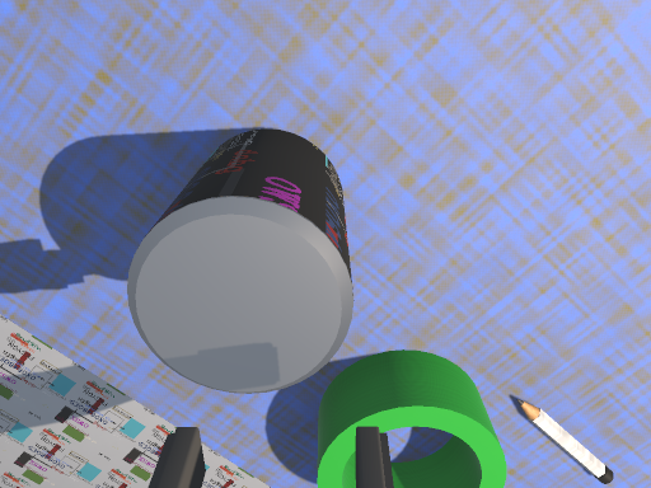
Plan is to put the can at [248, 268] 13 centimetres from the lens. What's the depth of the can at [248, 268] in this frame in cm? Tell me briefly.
Depth: 16.1 centimetres.

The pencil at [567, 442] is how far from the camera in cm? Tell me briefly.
Depth: 32.2 centimetres.

